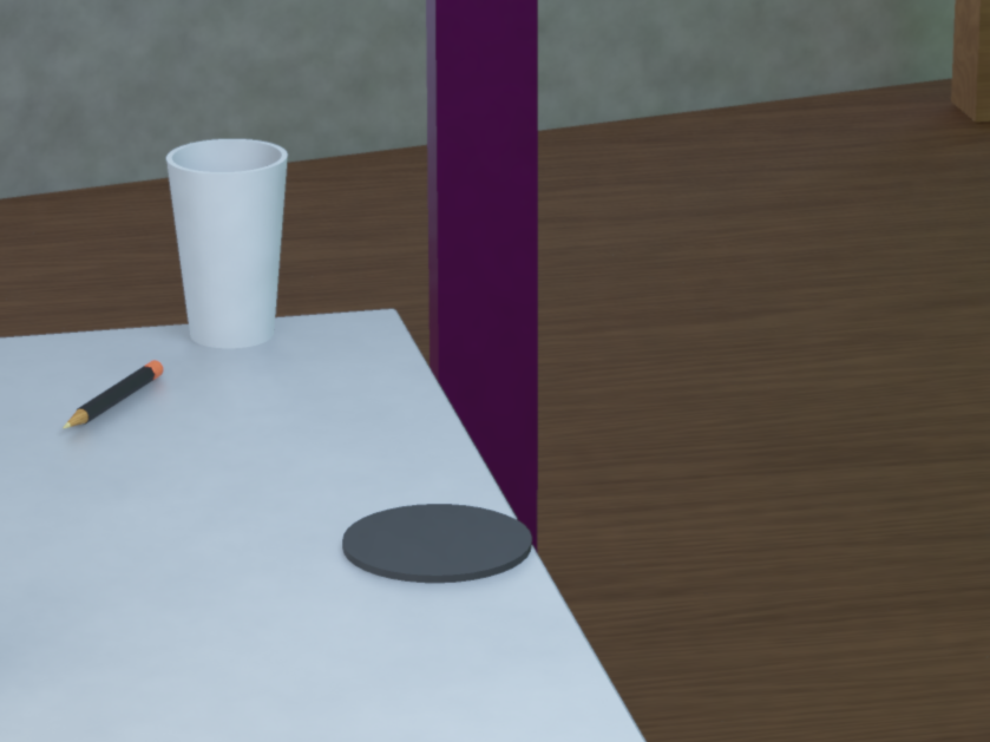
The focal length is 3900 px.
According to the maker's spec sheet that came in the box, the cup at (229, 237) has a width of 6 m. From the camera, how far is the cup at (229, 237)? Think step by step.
6 m can't be right, so I'll go by the picture.
True span ≈ 5.6 cm
Opposite edges: (178, 243), (280, 243)
Span in the image = 280 - 178 = 102 px
Depth = focal length * true span / span in the image = 3900 * 5.6 / 102 = 214.1 cm
